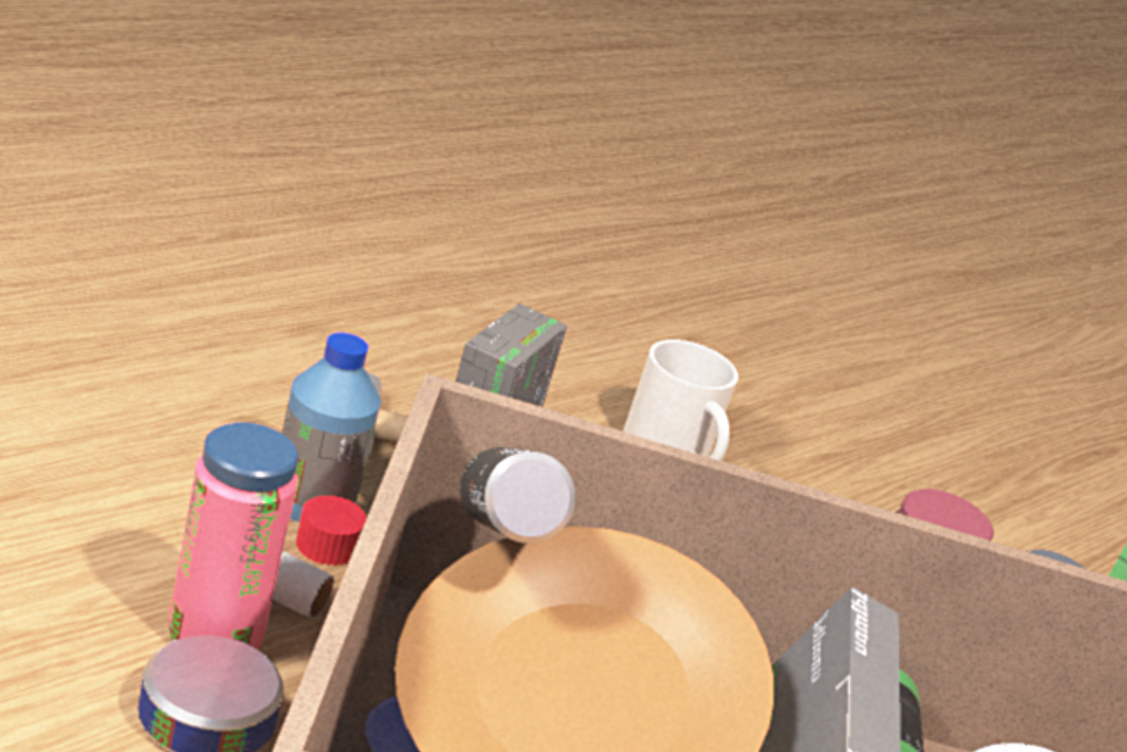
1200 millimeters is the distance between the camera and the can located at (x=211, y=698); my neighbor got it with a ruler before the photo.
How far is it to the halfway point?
600 millimeters

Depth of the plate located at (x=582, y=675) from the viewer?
1195 millimeters

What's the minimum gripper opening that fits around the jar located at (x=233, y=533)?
70 millimeters

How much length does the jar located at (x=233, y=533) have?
161 millimeters

